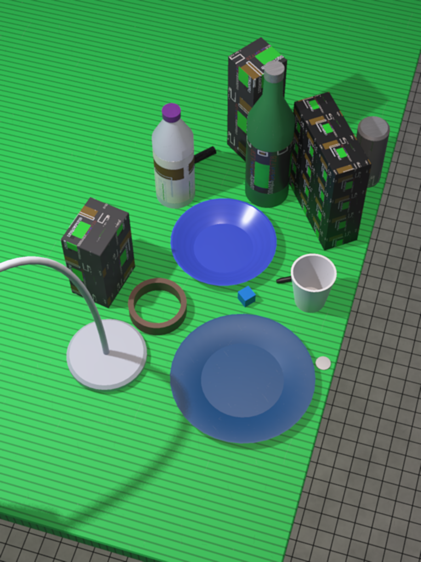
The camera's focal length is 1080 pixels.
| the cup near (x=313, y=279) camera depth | 1.75 m |
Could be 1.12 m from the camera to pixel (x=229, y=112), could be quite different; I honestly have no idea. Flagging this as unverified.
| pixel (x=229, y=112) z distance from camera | 1.85 m |
